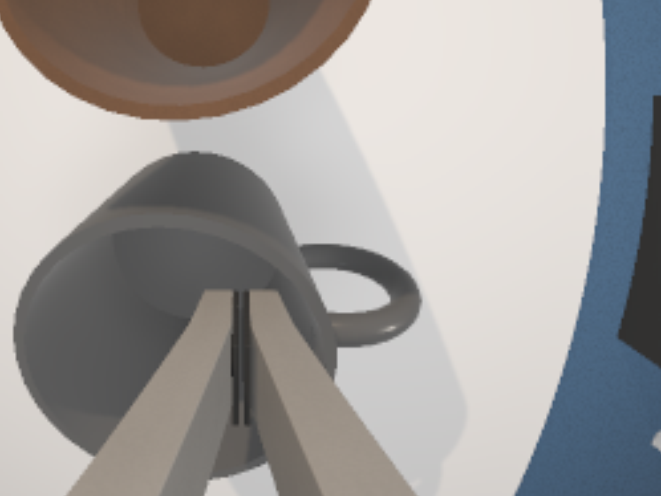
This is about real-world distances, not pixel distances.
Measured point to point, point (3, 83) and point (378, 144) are 6.6 inches apart.
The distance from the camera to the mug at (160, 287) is 7.6 inches.
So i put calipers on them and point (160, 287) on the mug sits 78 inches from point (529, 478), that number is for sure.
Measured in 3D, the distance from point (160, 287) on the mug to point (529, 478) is 78 inches.
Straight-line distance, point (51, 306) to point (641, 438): 101.8 inches.
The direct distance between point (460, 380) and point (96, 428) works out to 7.8 inches.
